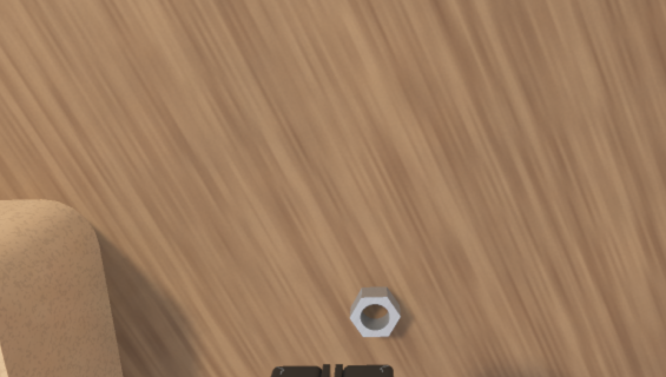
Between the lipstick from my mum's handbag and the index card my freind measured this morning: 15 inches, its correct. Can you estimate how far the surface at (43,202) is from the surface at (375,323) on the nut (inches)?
5 inches
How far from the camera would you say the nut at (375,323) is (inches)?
8 inches
